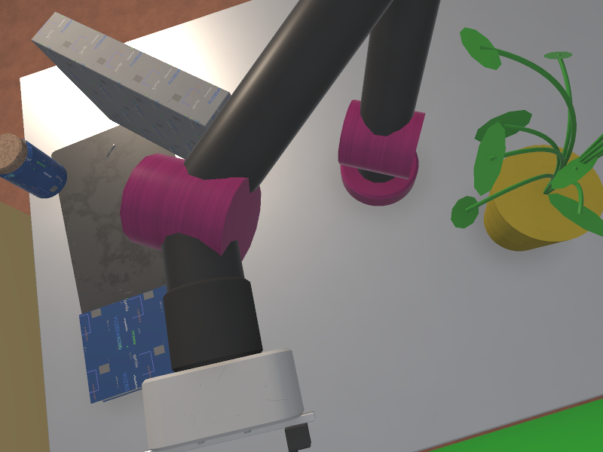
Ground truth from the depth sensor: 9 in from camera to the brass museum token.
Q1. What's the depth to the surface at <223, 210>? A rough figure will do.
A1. ~13 in

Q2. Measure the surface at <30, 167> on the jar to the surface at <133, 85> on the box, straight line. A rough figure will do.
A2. ~9 in

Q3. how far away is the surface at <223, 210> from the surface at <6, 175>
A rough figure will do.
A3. ~18 in

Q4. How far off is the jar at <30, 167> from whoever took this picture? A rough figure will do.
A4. ~25 in

